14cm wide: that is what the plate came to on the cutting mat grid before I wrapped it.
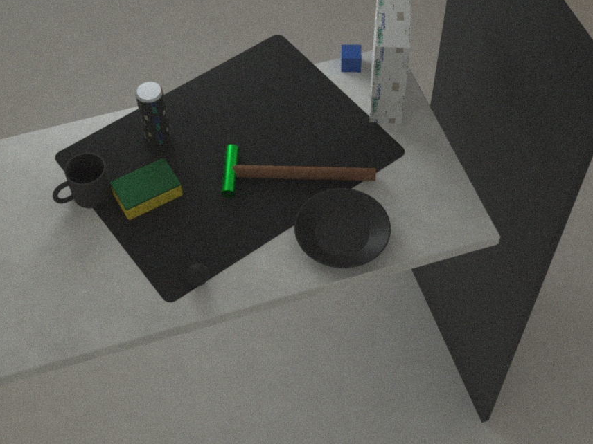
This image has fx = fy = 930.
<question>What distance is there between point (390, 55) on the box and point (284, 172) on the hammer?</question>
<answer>about 24cm</answer>
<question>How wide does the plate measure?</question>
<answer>14cm</answer>
